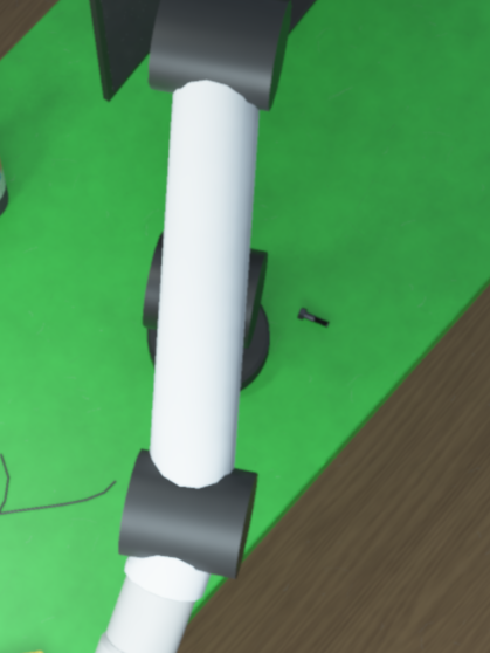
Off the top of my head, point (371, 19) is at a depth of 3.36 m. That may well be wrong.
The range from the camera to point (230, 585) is 3.29 m.
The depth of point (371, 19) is 2.79 m.
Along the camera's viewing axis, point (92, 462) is 2.61 m out.
